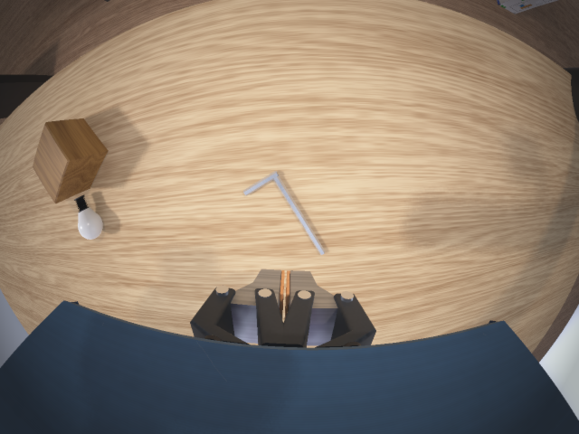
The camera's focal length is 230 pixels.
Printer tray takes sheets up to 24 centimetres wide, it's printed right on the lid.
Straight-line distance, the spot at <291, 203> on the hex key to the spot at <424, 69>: 15.2 centimetres.
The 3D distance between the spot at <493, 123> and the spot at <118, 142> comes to 33.9 centimetres.
